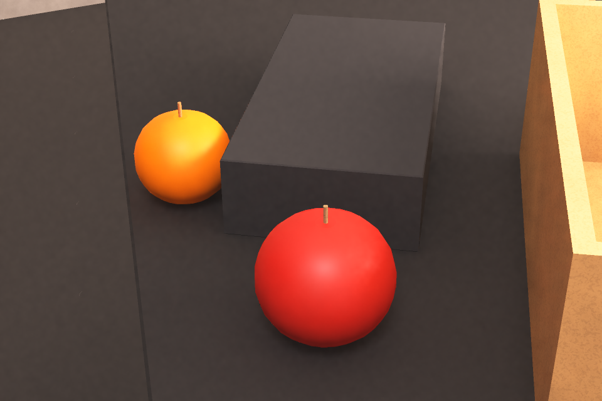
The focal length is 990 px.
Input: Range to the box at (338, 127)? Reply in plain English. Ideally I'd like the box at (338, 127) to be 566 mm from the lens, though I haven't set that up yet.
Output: Maybe 646 mm.
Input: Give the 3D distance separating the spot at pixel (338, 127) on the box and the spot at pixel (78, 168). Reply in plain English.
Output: approx 1776 mm
